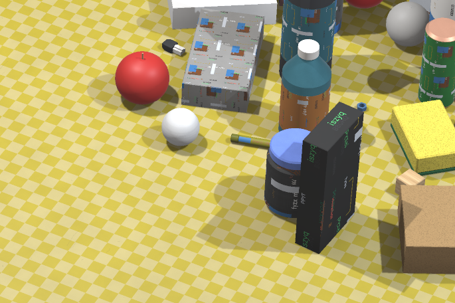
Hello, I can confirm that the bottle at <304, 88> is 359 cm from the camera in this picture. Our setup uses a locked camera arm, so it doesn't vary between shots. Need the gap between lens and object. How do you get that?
Distance from the camera = 359.0 cm (from the question)
So the depth is 359.0 cm.
